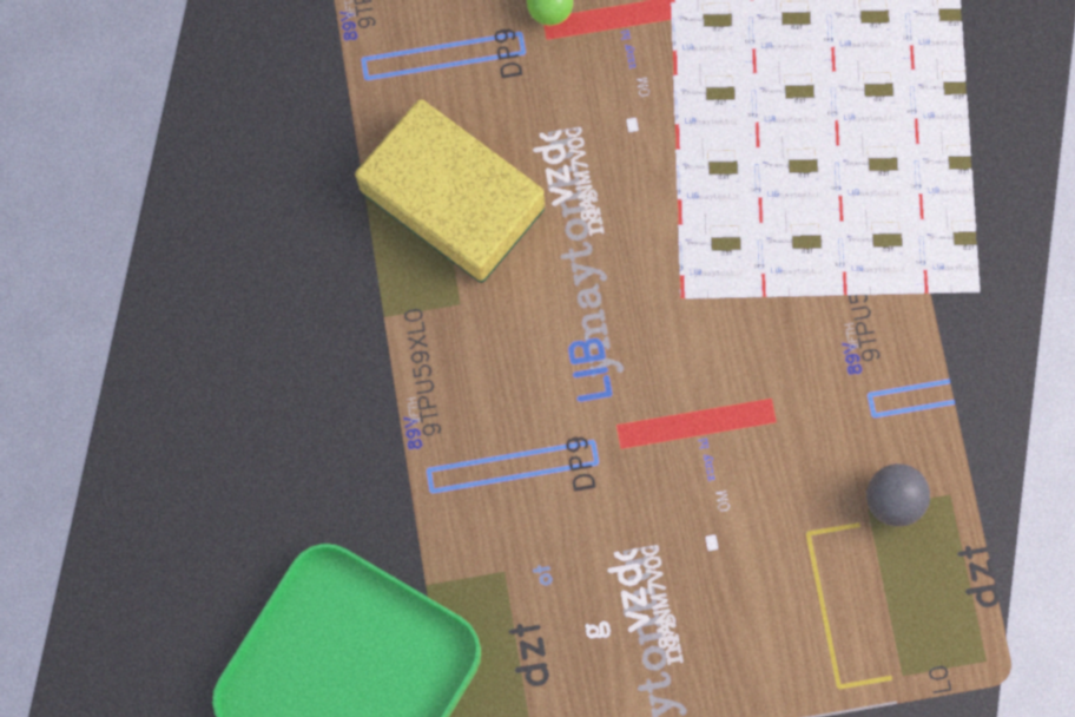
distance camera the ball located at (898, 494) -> 1.39 meters
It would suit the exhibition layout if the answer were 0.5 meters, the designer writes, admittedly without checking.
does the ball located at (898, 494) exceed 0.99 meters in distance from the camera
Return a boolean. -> True
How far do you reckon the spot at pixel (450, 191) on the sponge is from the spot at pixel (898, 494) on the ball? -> 0.37 meters
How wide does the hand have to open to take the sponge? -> 0.08 meters
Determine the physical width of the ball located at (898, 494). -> 0.04 meters
